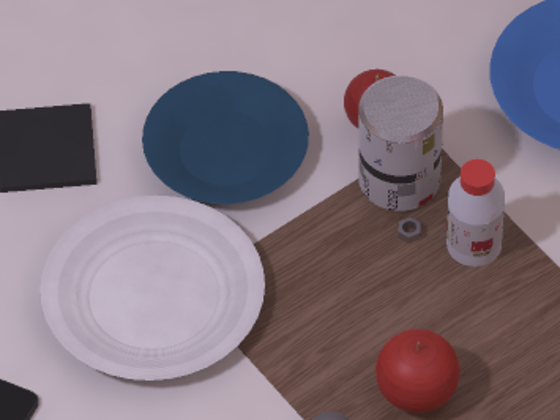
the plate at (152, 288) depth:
3.07 meters
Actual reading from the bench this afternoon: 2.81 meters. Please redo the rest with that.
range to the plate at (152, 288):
2.81 meters
